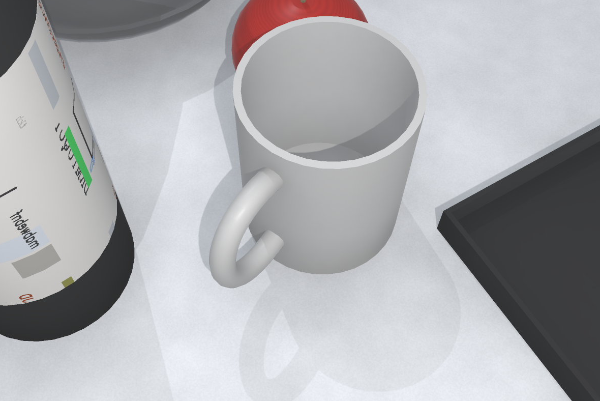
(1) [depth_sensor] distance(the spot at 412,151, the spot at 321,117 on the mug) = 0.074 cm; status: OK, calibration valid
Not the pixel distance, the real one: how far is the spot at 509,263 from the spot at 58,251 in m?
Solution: 0.193 m
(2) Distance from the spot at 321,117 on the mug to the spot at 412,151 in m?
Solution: 0.074 cm can't be right. It looks like about 0.074 m.
